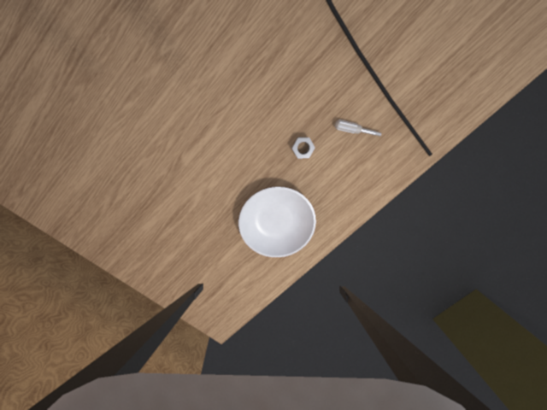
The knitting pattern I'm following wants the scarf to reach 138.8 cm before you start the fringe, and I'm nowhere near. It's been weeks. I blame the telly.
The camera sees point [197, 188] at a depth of 42.2 cm.
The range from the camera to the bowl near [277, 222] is 44.7 cm.
